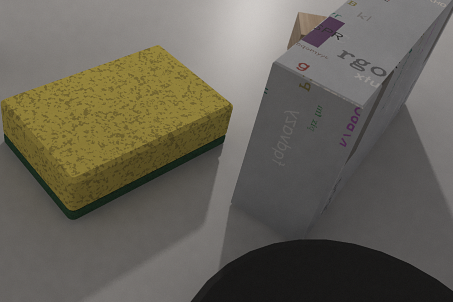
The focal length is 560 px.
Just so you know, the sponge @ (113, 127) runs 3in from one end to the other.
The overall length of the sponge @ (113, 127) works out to 3in.
